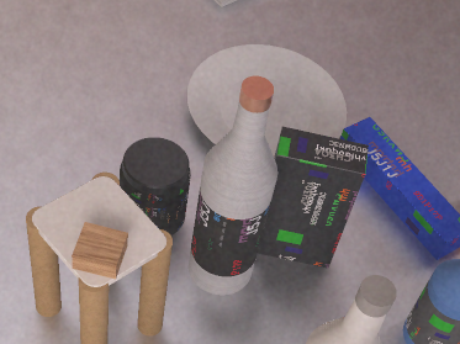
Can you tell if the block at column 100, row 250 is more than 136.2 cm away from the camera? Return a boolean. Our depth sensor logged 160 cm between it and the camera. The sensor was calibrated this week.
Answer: true
